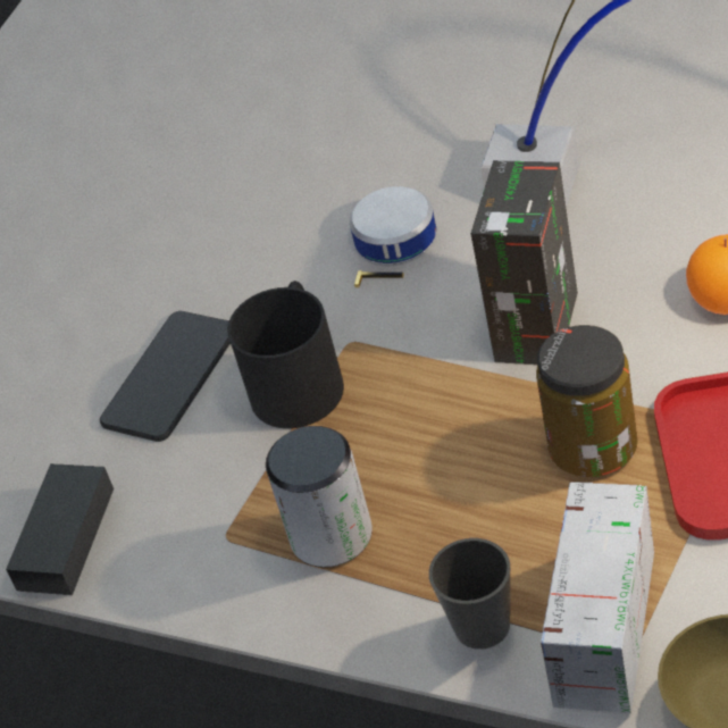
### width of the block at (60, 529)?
roughly 0.06 metres

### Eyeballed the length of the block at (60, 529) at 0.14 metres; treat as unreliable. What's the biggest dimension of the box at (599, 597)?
roughly 0.18 metres

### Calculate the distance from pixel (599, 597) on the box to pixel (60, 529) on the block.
roughly 0.51 metres

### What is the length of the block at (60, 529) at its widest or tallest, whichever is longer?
roughly 0.13 metres

